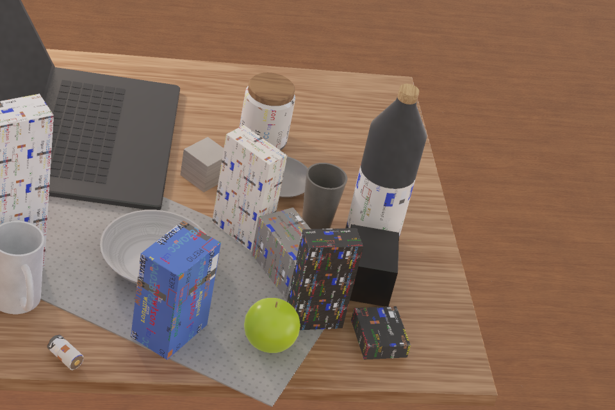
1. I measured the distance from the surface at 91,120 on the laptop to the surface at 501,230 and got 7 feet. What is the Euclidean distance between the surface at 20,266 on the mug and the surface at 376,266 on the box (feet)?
about 2.3 feet
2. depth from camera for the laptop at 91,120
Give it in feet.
about 10.4 feet
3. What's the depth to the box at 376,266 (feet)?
about 9.3 feet
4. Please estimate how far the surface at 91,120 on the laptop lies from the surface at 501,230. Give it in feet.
7 feet
